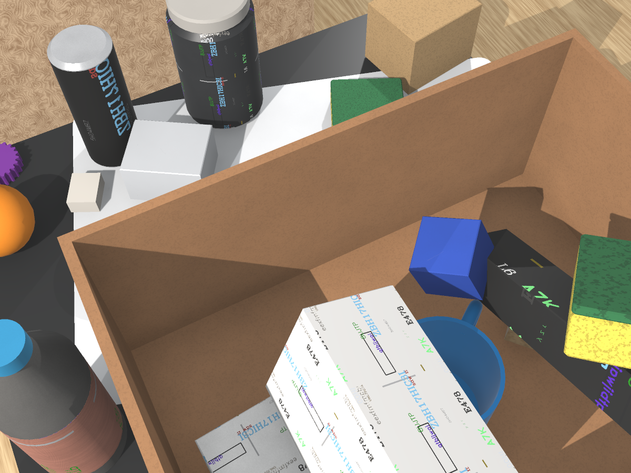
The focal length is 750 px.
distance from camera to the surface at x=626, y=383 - 444 millimeters.
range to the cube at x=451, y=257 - 514 millimeters.
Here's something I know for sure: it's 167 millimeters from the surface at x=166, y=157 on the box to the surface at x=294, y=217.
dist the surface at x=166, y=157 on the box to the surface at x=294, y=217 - 167 millimeters.
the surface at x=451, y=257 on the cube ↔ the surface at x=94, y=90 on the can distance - 347 millimeters.
